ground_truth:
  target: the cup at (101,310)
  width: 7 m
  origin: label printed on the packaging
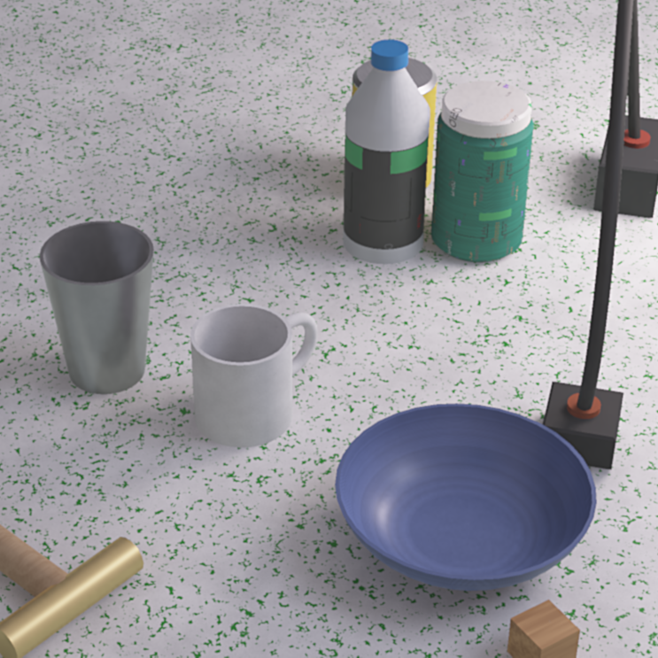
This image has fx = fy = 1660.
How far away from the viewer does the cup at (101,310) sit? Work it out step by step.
7 m can't be right, so I'll go by the picture.
Actual size ≈ 7.3 cm
Edge pixels: (55, 318), (150, 295)
Apparent size = sqrt((150 - 55)^2 + (318 - 295)^2) = 98 px
Distance = focal length * actual size / apparent size = 1660 * 7.3 / 98 = 123.7 cm
